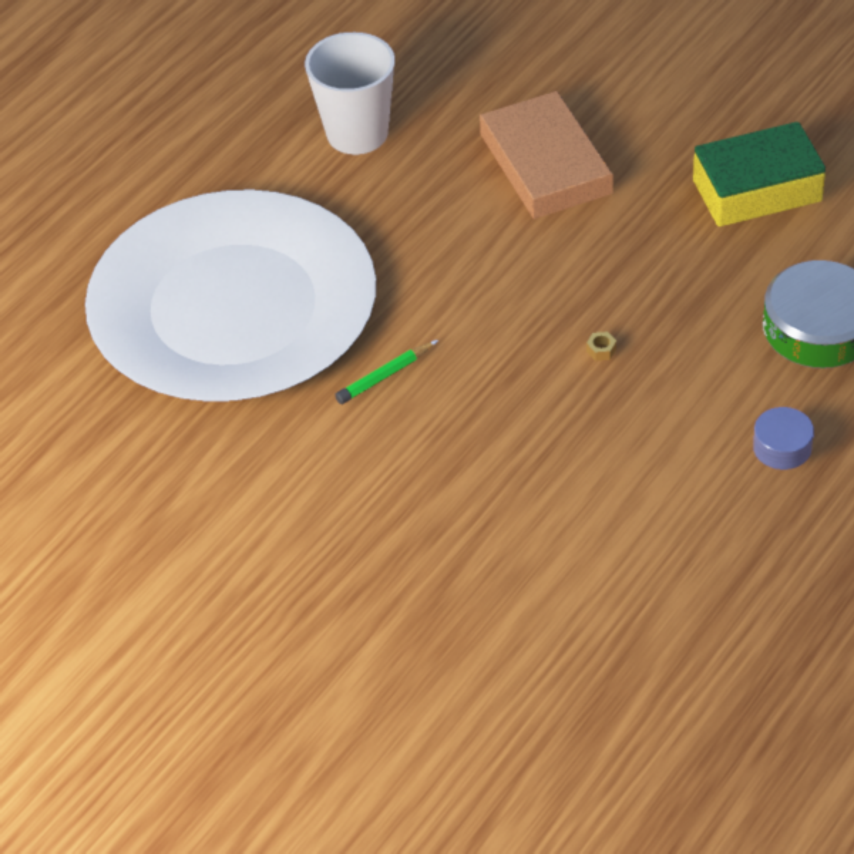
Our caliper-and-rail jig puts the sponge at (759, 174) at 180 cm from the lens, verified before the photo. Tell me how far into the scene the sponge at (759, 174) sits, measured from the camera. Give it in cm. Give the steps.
Depth ≈ 180.0 cm (your figure)
So the depth is 180.0 cm.
